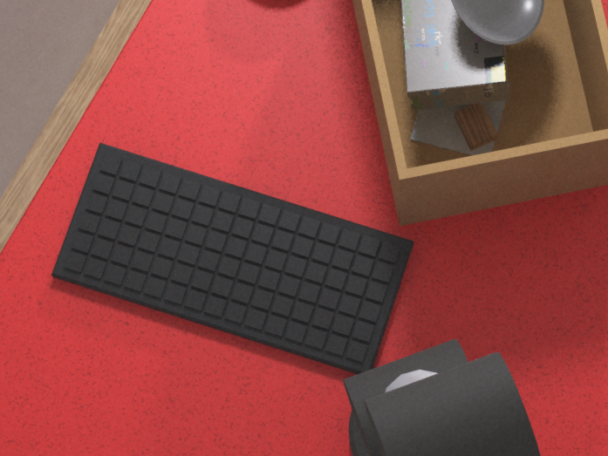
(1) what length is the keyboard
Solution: 0.3 m
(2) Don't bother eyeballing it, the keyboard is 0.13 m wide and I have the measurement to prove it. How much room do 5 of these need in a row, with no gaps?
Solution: 0.65 m
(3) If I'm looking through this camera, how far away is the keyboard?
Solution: 2.02 m
